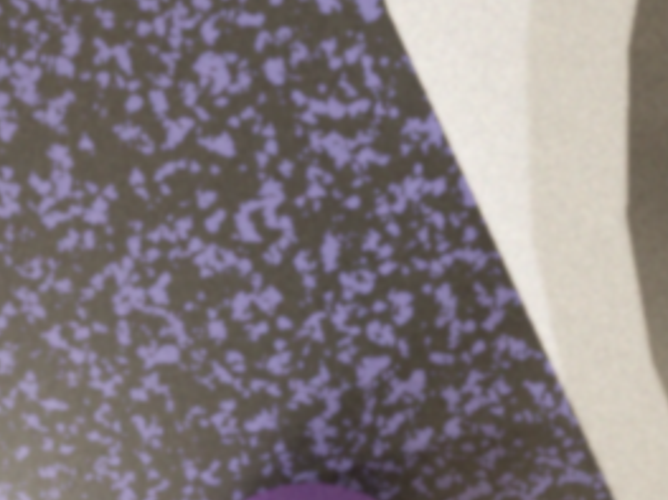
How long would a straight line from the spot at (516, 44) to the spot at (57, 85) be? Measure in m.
I'd say 0.11 m.

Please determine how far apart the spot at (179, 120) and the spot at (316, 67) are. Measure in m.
~0.02 m

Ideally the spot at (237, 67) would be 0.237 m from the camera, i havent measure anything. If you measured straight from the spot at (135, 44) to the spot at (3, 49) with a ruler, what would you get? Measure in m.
I get 0.017 m.

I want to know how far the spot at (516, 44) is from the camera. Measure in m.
0.03 m from the camera.

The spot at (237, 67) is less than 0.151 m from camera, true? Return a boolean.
true

